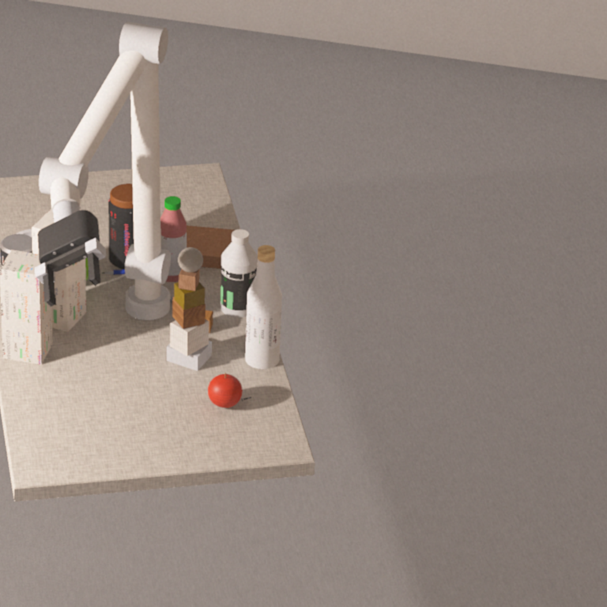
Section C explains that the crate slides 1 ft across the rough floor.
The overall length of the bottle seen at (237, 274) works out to 0.5 ft.
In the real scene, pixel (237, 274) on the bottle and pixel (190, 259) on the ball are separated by 0.7 ft, point to point.
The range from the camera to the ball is 13.4 ft.
